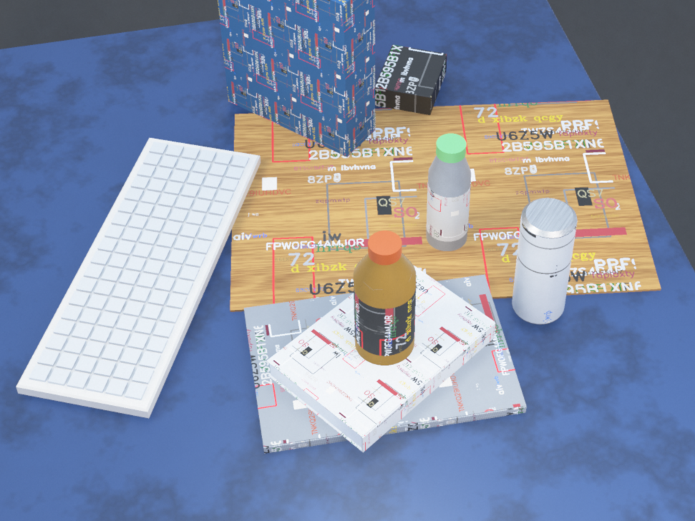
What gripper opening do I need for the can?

51 millimetres

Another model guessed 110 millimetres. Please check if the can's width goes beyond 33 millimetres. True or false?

true

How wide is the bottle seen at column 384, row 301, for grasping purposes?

56 millimetres

